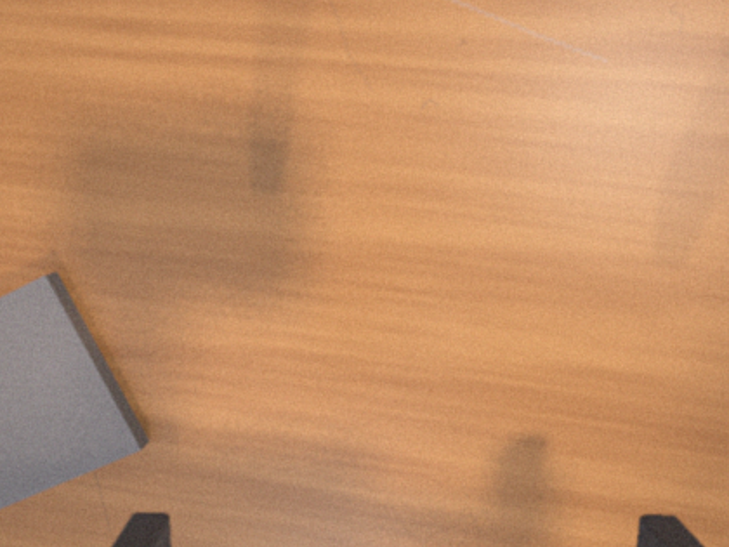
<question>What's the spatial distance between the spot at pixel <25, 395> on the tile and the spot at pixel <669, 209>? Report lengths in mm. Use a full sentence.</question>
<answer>The straight-line distance between the spot at pixel <25, 395> on the tile and the spot at pixel <669, 209> is 175 millimetres.</answer>
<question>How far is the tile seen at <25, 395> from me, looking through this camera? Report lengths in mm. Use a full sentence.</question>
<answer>Seen from the camera, the tile seen at <25, 395> lies at a depth of 172 millimetres.</answer>
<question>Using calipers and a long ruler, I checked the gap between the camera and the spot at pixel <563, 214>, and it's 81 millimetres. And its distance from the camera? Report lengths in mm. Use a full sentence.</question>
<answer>The camera sees the spot at pixel <563, 214> at a depth of 81 millimetres.</answer>
